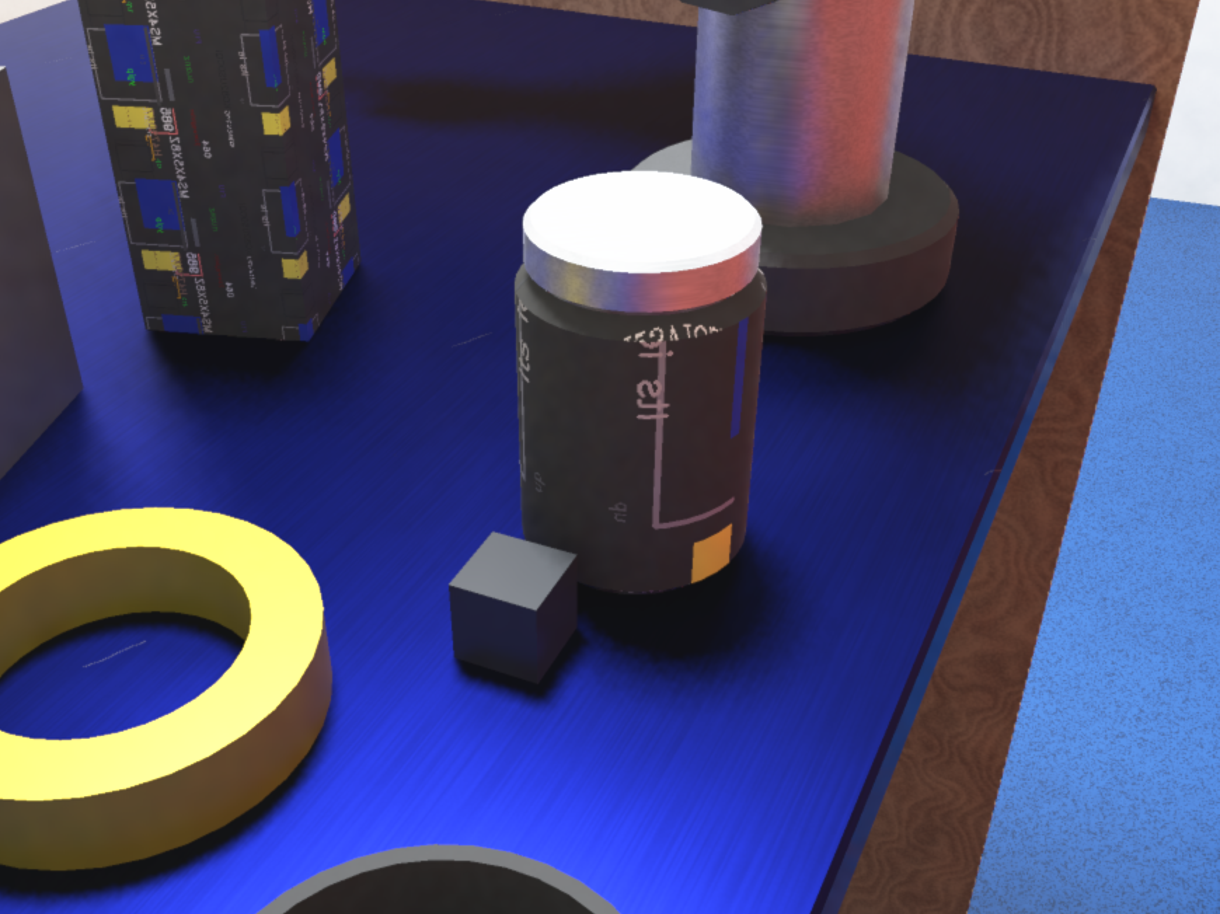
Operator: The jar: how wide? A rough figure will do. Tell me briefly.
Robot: Looks like 0.07 m.
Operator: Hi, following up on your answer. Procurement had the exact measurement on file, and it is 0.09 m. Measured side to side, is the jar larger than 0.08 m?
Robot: Yep
